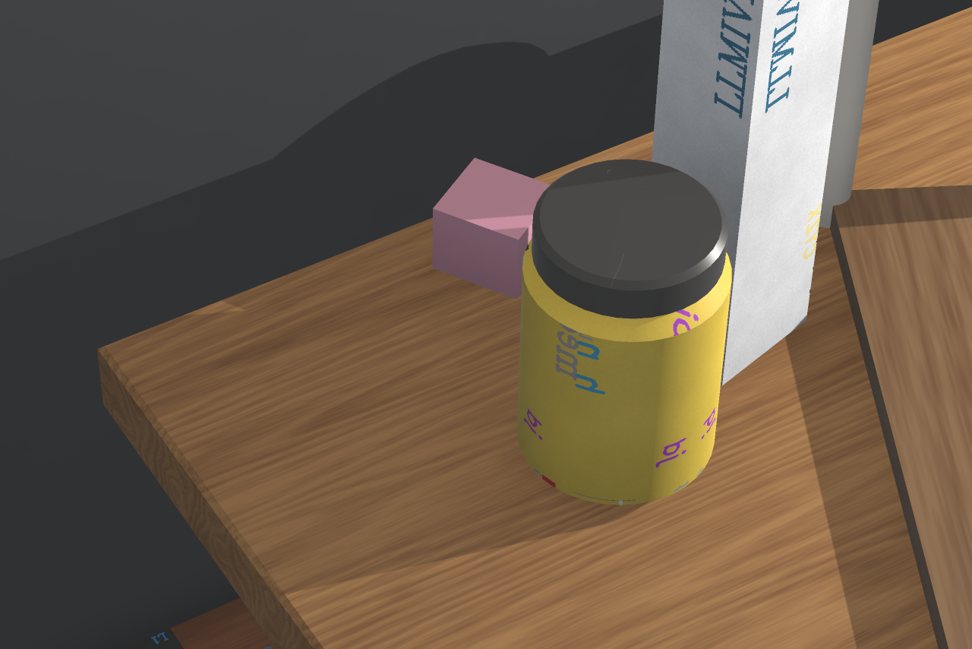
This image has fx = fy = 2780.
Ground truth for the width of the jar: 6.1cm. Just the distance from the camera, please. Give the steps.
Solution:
Actual size ≈ 6.1 cm, as given
Opposite edges: (520, 326), (725, 338)
Apparent size = √((725 - 520)² + (338 - 326)²) = 205 px
Depth = focal length · actual size / apparent size = 2780 · 6.1 / 205 = 82.7 cm
